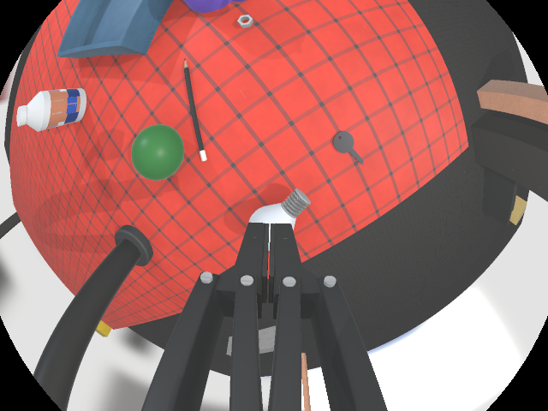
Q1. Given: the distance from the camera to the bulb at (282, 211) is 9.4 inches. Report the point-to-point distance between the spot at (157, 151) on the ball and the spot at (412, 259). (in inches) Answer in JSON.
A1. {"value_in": 91.8}

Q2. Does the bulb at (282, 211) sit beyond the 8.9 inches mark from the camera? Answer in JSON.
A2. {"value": true}

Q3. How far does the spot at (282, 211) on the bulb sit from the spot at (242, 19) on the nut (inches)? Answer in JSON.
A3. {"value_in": 11}

